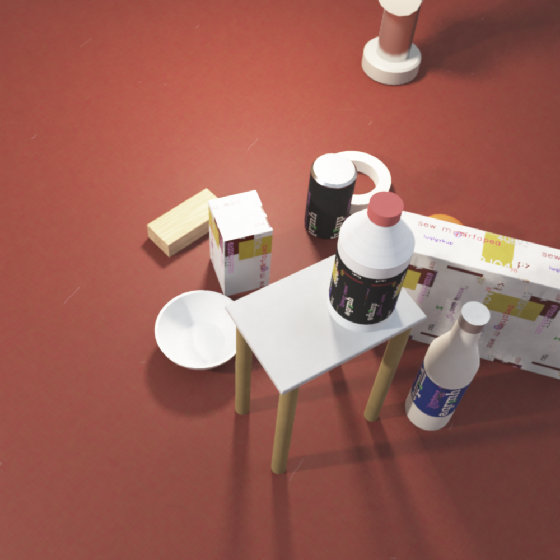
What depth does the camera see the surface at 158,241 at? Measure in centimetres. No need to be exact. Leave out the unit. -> 107
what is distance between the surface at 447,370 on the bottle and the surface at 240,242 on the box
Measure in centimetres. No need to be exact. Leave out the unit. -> 31
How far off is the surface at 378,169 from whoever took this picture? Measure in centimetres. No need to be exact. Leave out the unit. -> 117
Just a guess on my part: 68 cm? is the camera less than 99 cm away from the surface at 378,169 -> No.
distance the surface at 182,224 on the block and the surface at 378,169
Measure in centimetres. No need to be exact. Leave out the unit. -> 33
